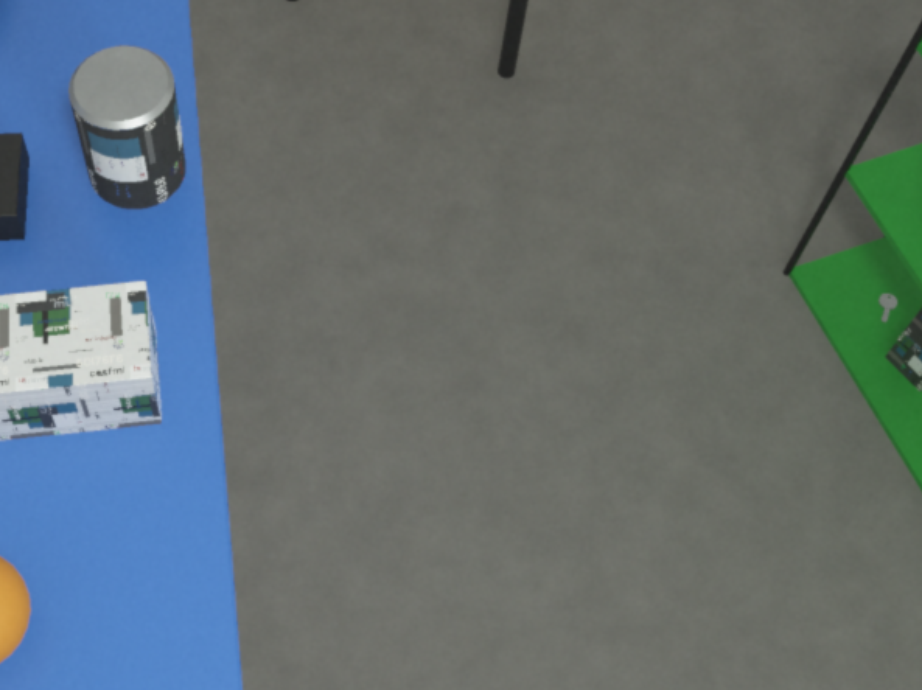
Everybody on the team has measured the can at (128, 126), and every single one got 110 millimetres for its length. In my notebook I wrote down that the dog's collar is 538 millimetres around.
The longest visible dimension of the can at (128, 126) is 110 millimetres.
